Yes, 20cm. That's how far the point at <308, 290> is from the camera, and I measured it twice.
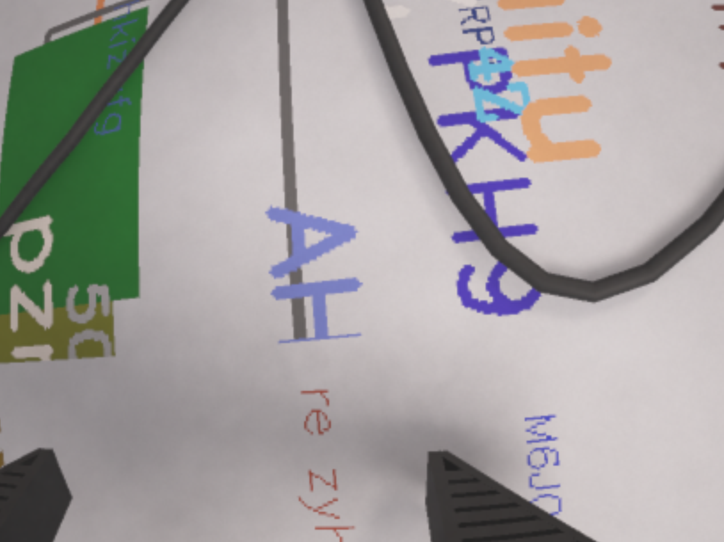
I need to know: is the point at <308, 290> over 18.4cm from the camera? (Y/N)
Y
